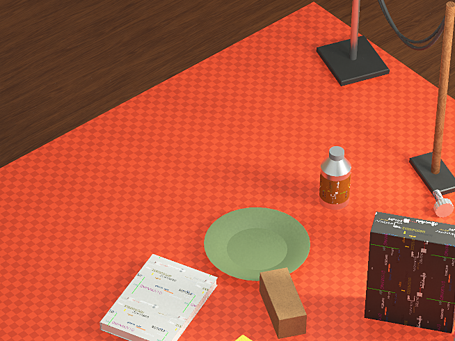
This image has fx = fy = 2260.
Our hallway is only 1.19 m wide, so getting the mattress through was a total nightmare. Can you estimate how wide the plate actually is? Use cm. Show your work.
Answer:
Distance ≈ 440.7 cm
Edges: (204, 244), (309, 244)
Size in pixels = 309 - 204 = 105 px
Physical size = distance * size in pixels / focal length = 440.7 * 105 / 2260 = 20.5 cm
